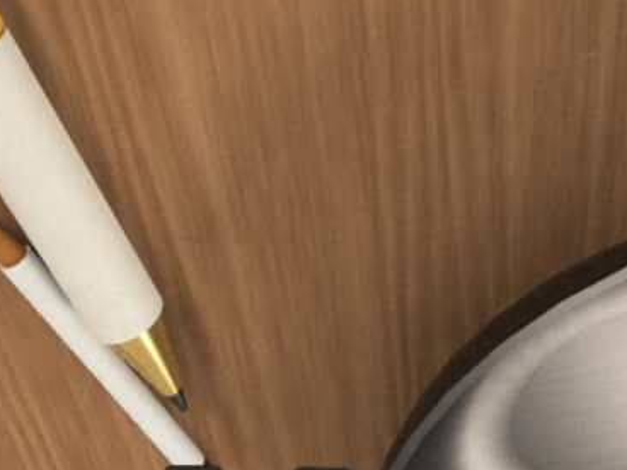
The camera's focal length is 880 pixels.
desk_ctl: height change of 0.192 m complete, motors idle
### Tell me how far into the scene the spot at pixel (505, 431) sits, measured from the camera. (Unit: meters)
About 0.248 m.

